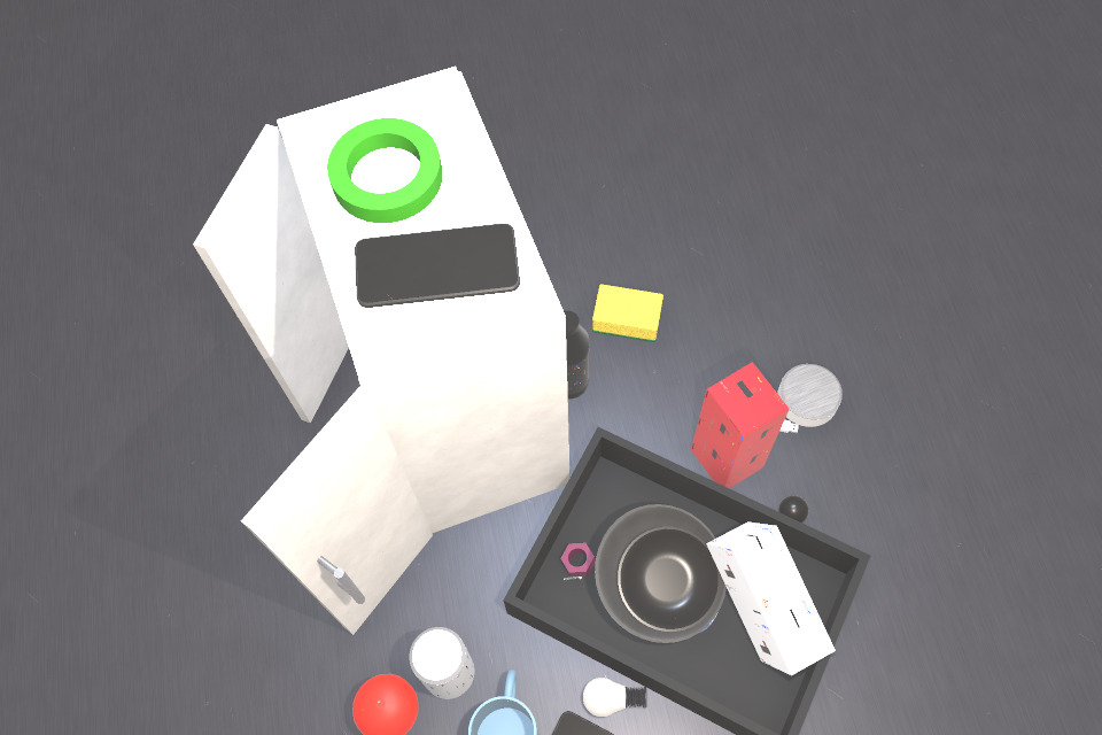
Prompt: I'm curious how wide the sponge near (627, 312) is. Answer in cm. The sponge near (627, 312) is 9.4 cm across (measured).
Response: 9.4

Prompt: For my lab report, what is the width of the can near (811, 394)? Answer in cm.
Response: 8.4

